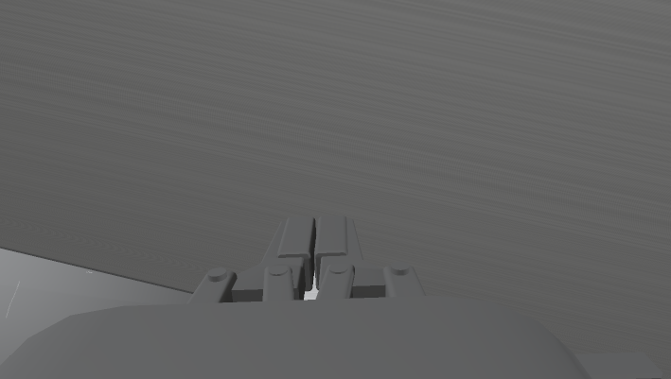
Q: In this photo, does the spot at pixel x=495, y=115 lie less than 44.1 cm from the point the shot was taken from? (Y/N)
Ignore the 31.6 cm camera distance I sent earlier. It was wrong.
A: Y
